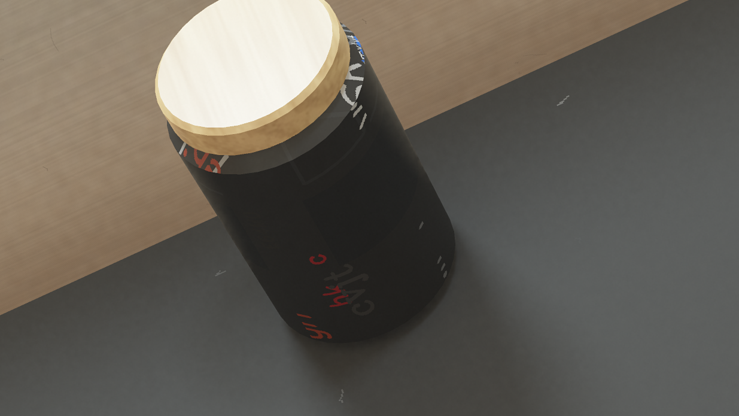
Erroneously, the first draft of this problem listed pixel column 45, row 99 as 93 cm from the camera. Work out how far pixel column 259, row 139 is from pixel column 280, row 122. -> I get 1 cm.
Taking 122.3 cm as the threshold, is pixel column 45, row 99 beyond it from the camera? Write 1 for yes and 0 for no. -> 0
